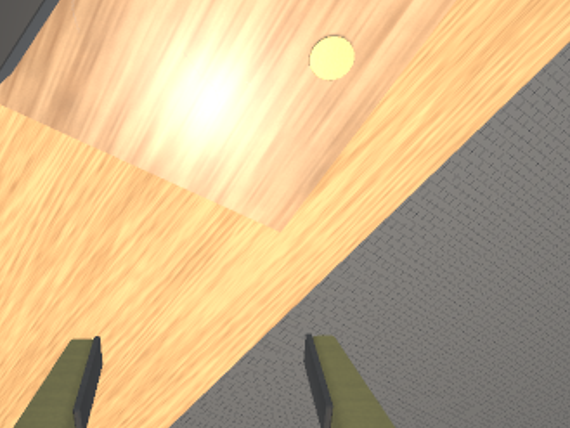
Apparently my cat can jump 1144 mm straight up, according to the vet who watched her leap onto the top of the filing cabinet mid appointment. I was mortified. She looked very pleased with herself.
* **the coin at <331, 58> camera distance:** 285 mm
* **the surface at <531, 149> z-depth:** 1152 mm
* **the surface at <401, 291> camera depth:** 1352 mm
